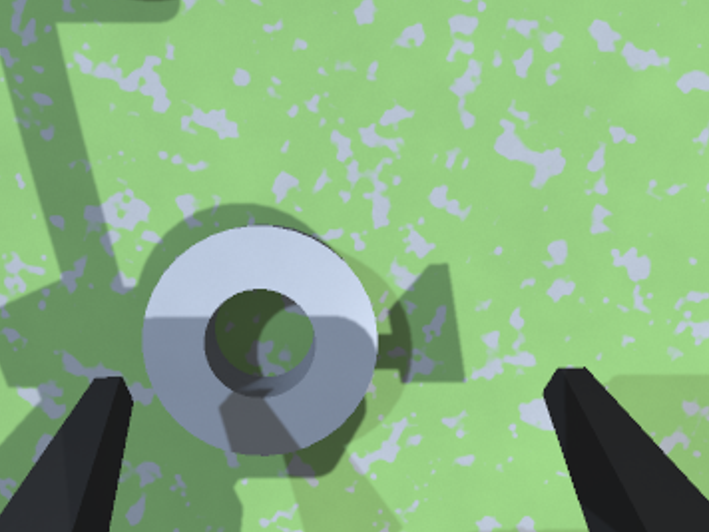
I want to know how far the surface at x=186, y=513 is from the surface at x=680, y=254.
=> approximately 0.182 metres
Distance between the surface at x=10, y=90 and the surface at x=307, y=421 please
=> approximately 0.134 metres
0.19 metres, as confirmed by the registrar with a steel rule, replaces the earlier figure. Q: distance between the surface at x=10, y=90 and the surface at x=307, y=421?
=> 0.19 metres
